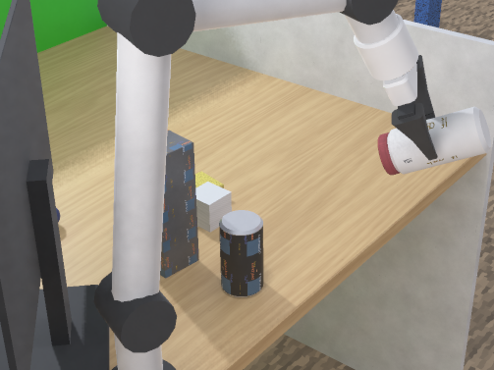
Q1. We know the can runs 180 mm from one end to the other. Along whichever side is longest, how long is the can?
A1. 180 mm.

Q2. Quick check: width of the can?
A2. 86 mm.

